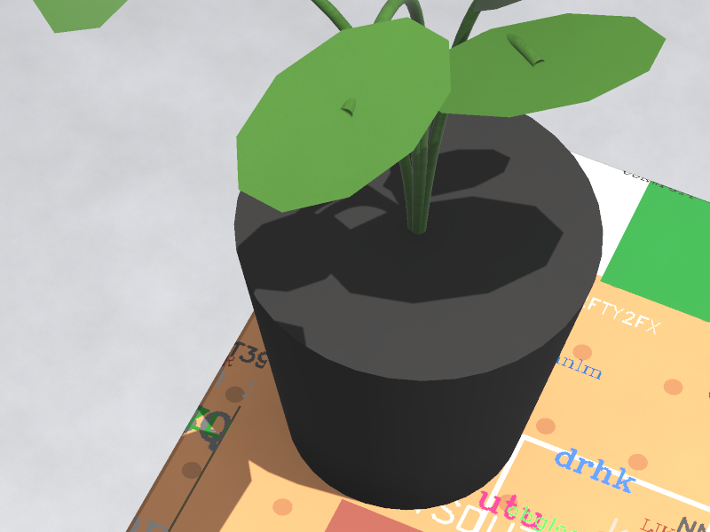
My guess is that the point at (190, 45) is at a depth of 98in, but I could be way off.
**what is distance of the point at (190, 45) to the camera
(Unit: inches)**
84.2in

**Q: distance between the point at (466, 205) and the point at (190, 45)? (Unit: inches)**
41.9in

